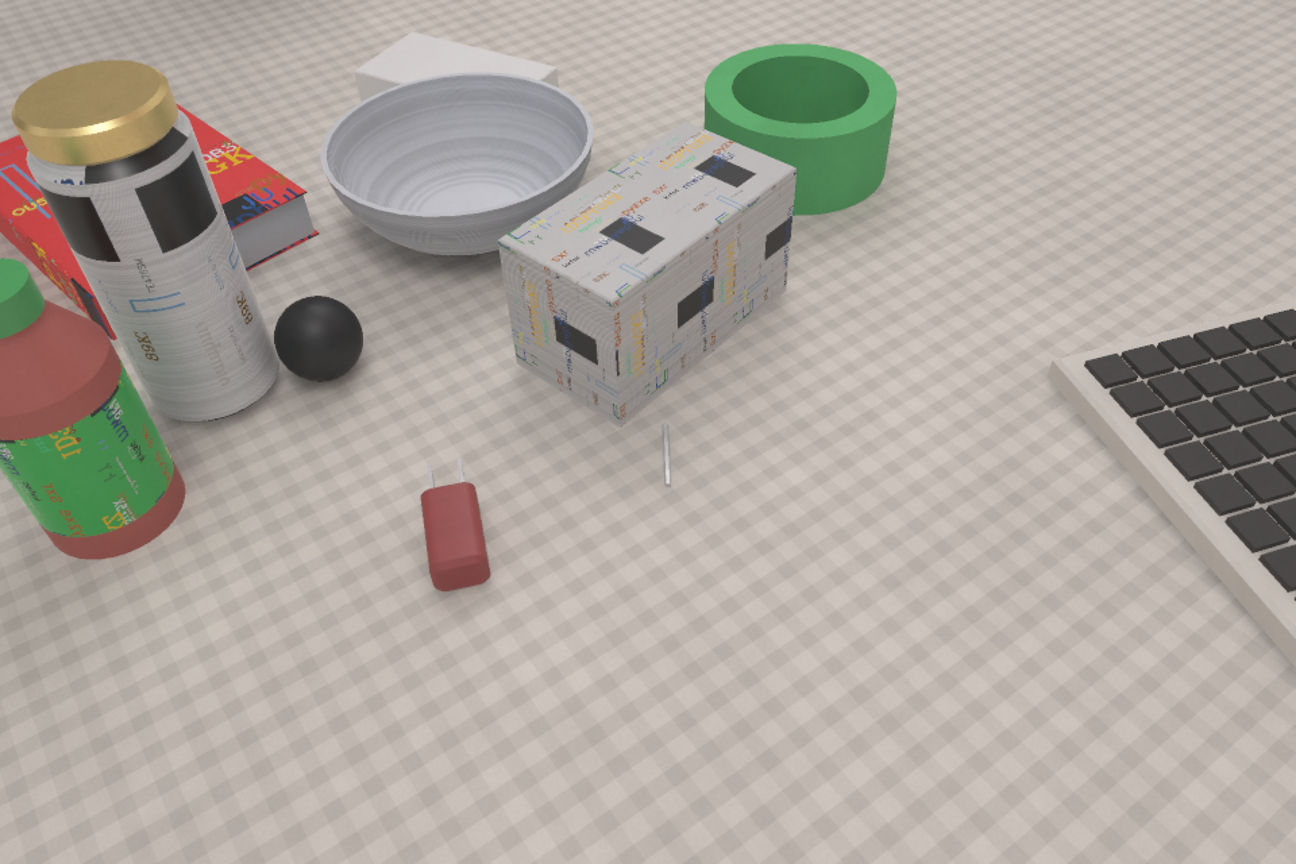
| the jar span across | 2.3 inches. |
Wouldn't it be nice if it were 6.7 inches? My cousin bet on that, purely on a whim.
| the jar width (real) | 2.3 inches. |
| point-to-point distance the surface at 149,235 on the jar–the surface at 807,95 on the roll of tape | 15.1 inches. |
